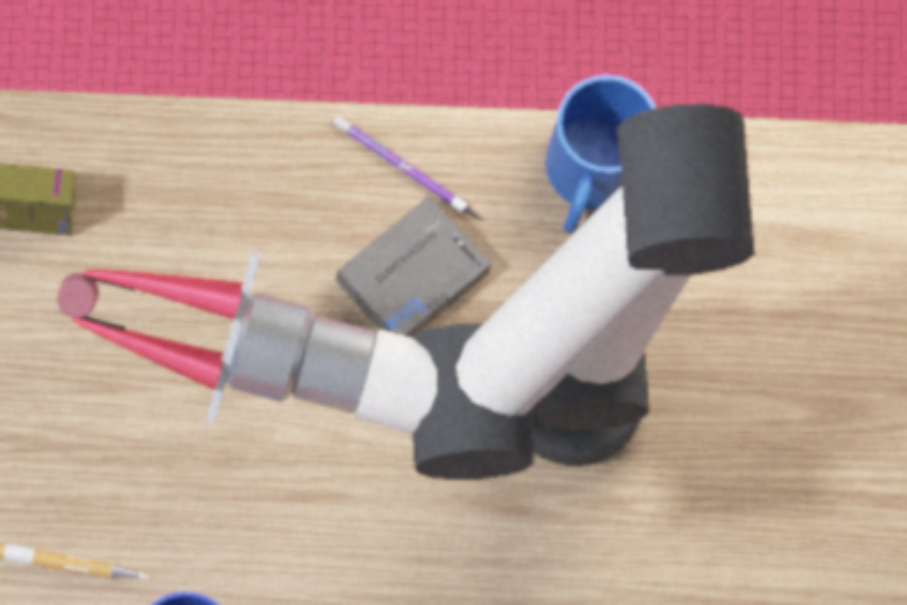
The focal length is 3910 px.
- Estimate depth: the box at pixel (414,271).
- 2.85 m
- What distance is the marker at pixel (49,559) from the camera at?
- 2.82 m
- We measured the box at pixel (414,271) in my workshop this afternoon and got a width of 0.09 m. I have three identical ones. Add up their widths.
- 0.27 m
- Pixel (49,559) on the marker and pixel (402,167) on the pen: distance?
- 0.38 m
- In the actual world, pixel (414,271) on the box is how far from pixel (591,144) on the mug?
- 0.17 m
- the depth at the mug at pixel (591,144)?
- 2.81 m
